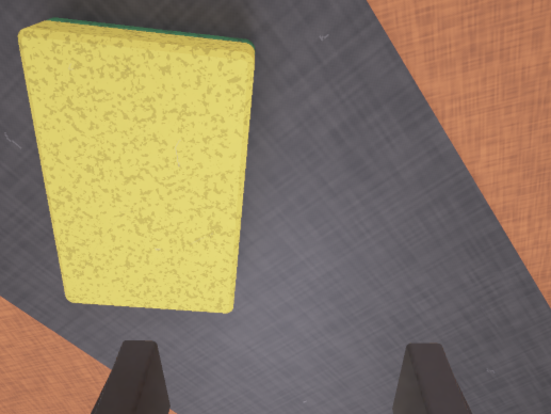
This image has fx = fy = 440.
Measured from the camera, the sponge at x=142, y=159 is 0.159 m away.
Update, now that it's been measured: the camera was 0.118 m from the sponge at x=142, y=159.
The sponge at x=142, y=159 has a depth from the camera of 0.118 m.
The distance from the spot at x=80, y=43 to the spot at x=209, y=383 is 0.147 m.
